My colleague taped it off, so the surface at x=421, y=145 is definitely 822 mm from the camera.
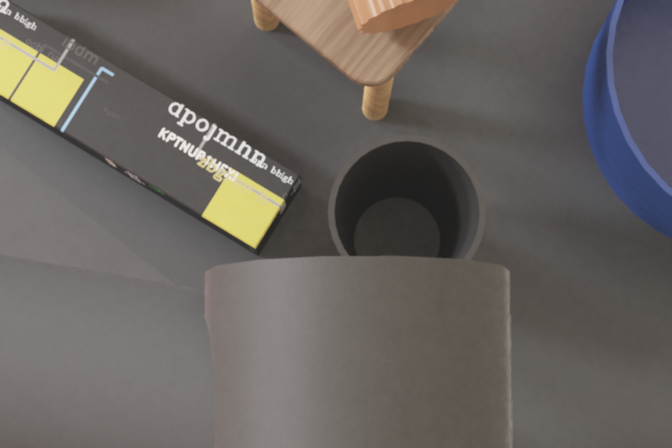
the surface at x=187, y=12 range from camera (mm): 942
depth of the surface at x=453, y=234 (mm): 883
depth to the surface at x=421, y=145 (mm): 822
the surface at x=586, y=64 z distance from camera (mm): 936
